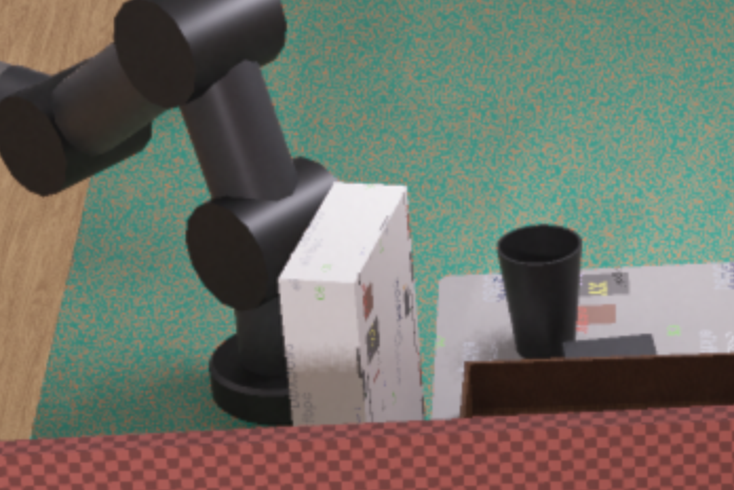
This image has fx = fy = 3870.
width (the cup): 0.2 feet
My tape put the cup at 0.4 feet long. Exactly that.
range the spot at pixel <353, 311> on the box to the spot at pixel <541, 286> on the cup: 1.1 feet
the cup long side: 0.4 feet
